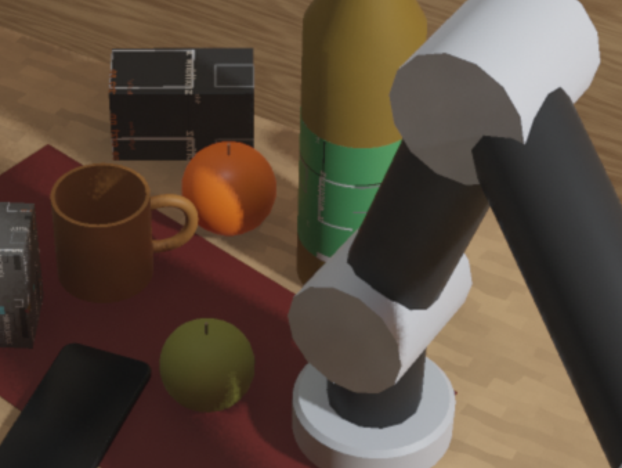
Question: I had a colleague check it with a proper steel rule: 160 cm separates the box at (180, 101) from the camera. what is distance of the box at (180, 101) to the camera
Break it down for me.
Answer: Depth = 160.0 cm (from the question)
So the depth is 160.0 cm.
